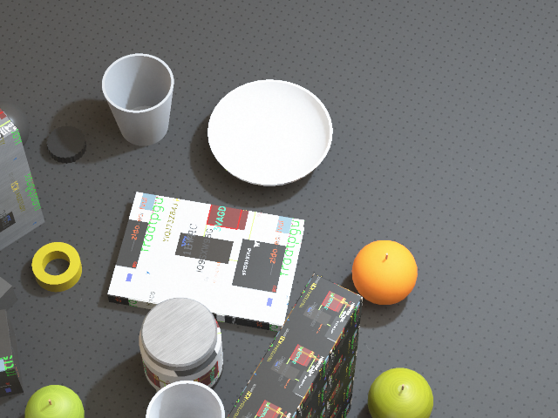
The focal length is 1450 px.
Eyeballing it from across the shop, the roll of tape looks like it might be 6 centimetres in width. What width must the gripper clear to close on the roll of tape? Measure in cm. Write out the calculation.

Distance ~ 166.0 cm
Endpoints: (34, 274), (79, 259)
Apparent size = sqrt((79 - 34)**2 + (274 - 259)**2) = 47 px
True size = distance * apparent size / focal length = 166.0 * 47 / 1450 = 5.4 cm
